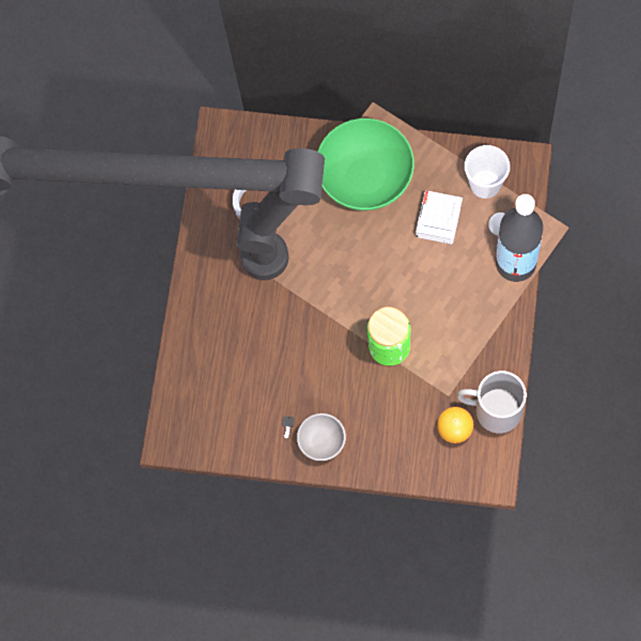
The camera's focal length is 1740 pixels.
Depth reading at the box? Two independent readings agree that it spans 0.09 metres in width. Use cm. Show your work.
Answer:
True span ≈ 9.0 cm (from the question)
Edges: (420, 213), (456, 221)
Span in pixels = √((456 − 420)² + (221 − 213)²) = 37 px
Distance = focal length × true span ÷ span in pixels = 1740 × 9.0 ÷ 37 = 423.2 cm
